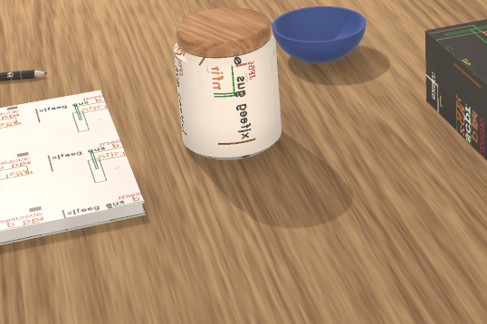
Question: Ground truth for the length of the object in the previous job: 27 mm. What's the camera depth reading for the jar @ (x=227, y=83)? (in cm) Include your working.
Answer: Physical size ≈ 13.2 cm
Endpoints: (221, 8), (232, 159)
Apparent size = √((232 − 221)² + (159 − 8)²) = 151 px
Focal length ≈ 1230 px
Depth = focal length × physical size / apparent size = 1230 × 13.2 / 151 = 107.5 cm
